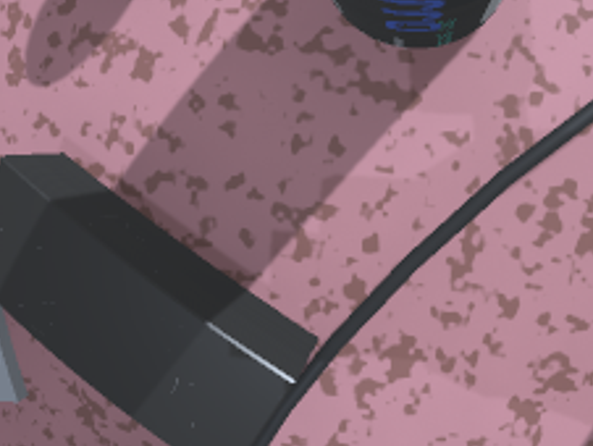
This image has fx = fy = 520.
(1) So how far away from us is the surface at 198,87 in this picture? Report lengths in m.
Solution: 0.155 m
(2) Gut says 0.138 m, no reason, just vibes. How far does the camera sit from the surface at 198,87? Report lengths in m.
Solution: 0.155 m
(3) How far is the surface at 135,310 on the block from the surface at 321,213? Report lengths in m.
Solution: 0.059 m
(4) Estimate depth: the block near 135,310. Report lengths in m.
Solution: 0.133 m
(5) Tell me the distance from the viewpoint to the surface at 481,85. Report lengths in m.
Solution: 0.135 m
